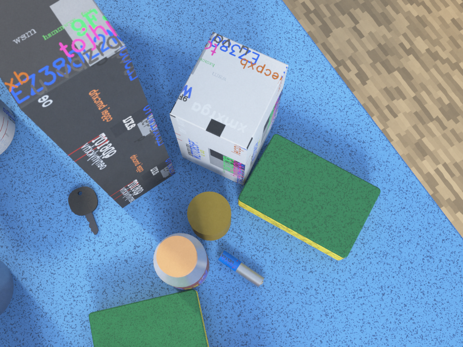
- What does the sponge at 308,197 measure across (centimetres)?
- 7.4 centimetres
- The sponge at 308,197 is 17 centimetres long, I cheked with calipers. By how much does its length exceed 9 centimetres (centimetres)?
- 8 centimetres
